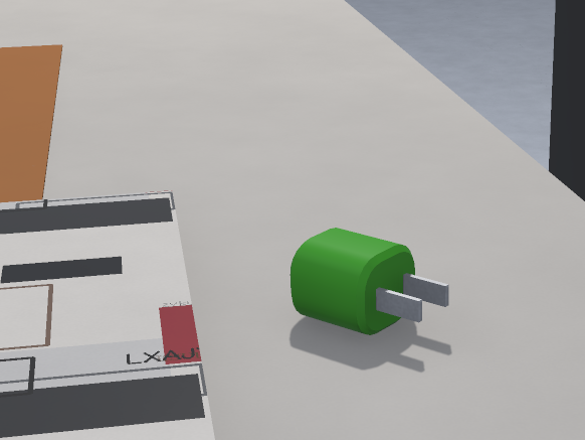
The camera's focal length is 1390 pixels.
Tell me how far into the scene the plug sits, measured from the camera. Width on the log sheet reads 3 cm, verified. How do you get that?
Physical size = 3.0 cm, as given
Endpoints: (357, 332), (381, 240)
Size in pixels = √((381 − 357)² + (332 − 240)²) = 95 px
Distance = focal length × physical size ÷ size in pixels = 1390 × 3.0 ÷ 95 = 43.9 cm
